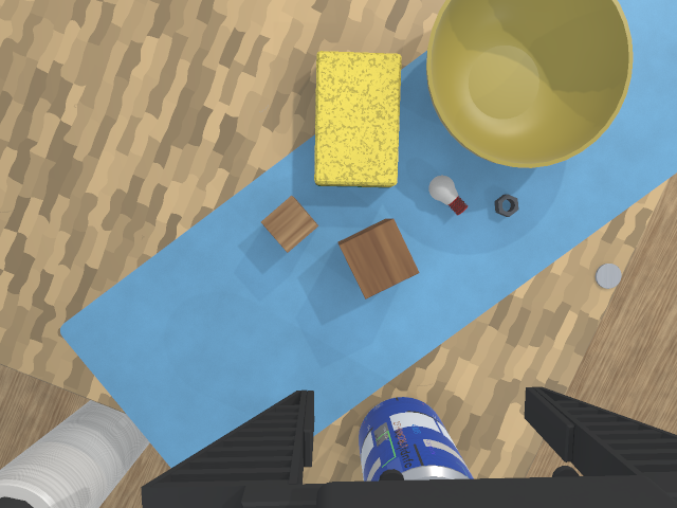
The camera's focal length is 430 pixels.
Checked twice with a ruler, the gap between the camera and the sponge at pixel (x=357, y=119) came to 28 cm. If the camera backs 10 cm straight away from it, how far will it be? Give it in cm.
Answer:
Going by the figure you gave, it's 38 cm.
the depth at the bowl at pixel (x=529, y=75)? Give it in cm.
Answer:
The bowl at pixel (x=529, y=75) is at a depth of 30 cm.
